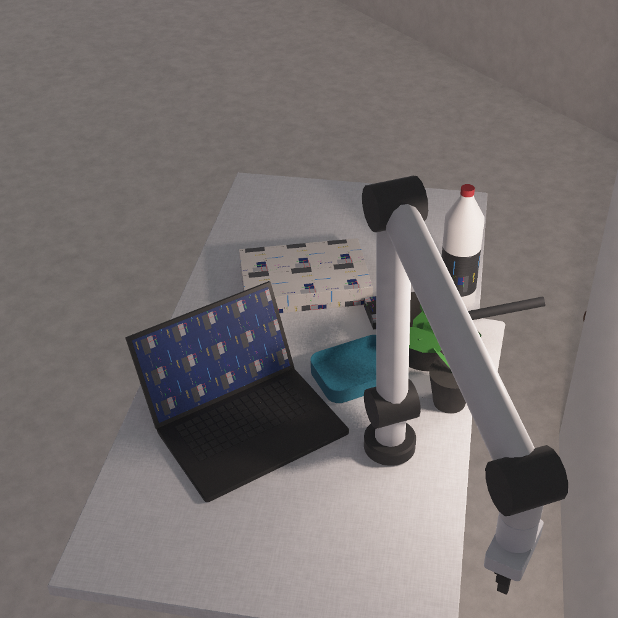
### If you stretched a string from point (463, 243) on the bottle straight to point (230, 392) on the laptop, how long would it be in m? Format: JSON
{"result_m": 0.62}

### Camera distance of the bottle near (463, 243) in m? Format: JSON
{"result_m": 2.09}

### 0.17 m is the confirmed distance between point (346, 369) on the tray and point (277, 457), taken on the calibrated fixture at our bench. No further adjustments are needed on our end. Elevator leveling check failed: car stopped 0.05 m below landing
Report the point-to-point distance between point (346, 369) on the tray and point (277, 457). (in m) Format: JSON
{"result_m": 0.17}

